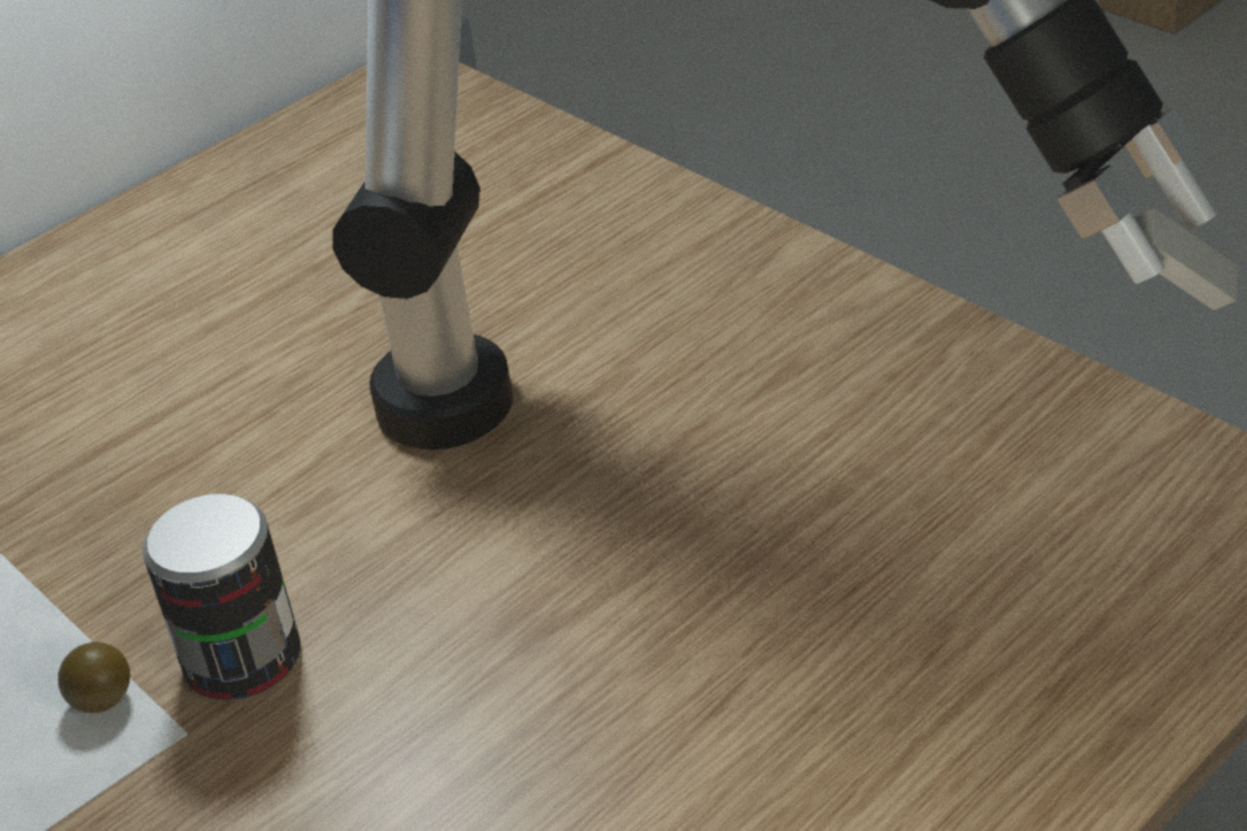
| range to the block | 1169 mm. |
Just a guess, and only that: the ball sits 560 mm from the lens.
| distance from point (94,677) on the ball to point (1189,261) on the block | 699 mm. |
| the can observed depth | 1150 mm. |
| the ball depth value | 1179 mm. |
